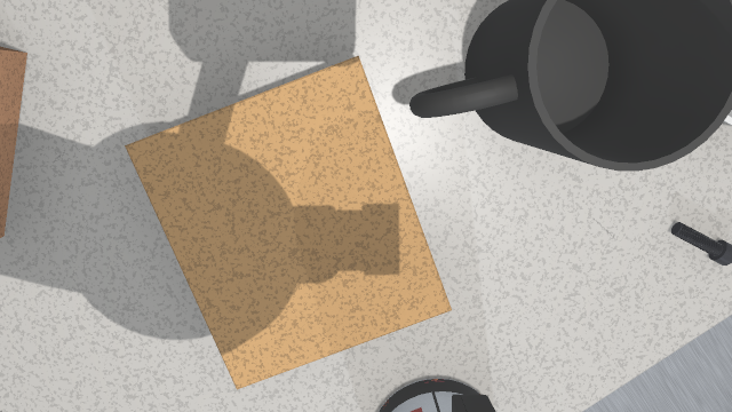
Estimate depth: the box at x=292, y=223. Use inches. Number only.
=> 11.2
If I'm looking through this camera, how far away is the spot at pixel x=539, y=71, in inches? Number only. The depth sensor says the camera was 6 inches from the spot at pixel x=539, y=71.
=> 6
